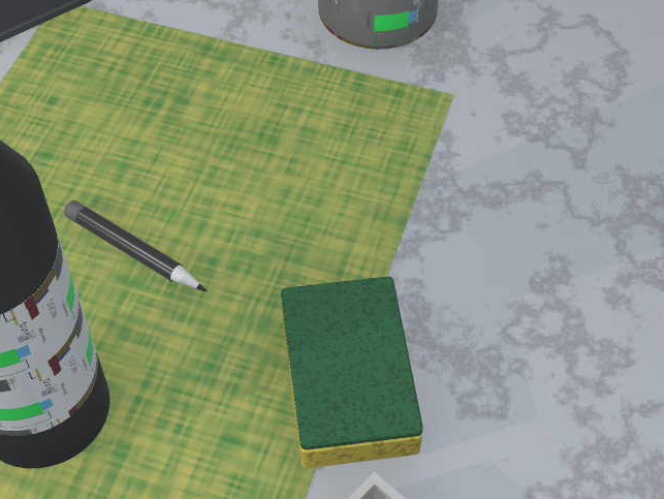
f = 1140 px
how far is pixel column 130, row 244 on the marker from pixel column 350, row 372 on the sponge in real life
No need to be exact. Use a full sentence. A string stretched from pixel column 350, row 372 on the sponge to pixel column 130, row 244 on the marker would measure 7 in.
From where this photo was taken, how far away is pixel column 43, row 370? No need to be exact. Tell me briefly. Pixel column 43, row 370 is at a depth of 22 in.
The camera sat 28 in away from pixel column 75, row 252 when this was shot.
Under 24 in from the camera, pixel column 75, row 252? nope
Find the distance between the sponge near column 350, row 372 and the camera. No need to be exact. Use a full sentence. The sponge near column 350, row 372 sits 25 in from the camera.
